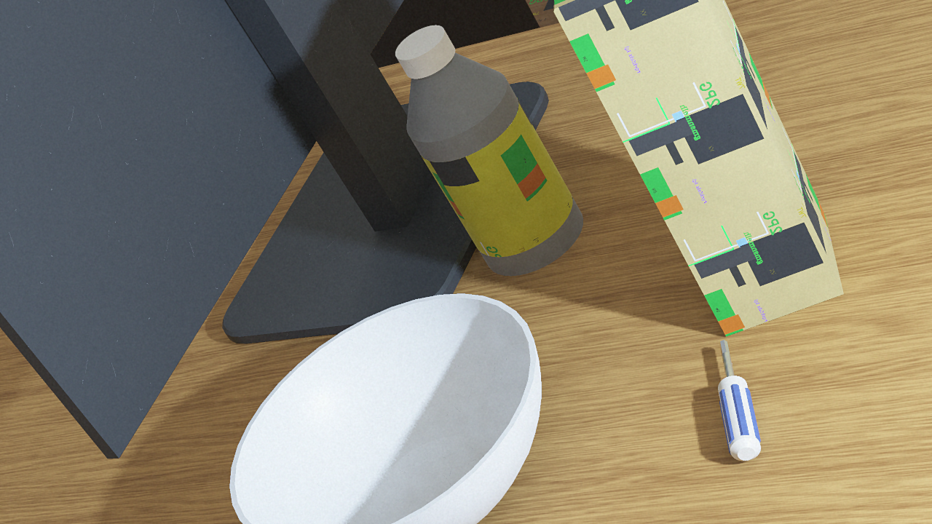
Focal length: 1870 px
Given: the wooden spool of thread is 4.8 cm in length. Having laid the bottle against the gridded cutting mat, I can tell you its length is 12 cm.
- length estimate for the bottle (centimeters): 12
